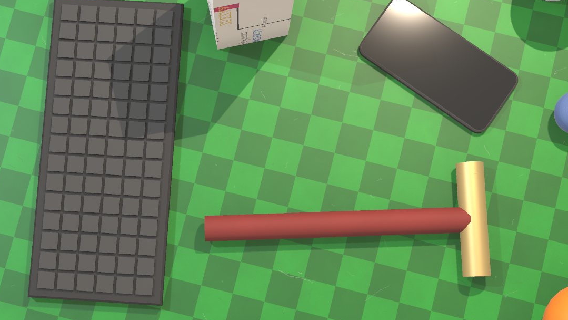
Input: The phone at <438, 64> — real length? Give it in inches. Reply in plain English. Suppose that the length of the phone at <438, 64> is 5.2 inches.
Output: I'll go with the given 5.2 inches.
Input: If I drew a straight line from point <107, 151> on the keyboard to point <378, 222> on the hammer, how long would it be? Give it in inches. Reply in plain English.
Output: Straight line: 9.5 inches.
